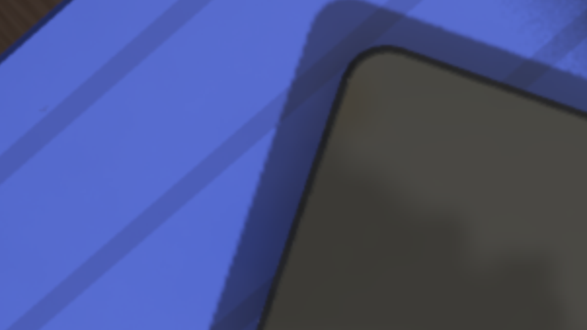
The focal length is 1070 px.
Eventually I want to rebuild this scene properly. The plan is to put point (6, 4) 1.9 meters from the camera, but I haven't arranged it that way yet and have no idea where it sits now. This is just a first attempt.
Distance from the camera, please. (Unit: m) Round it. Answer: about 0.85 meters
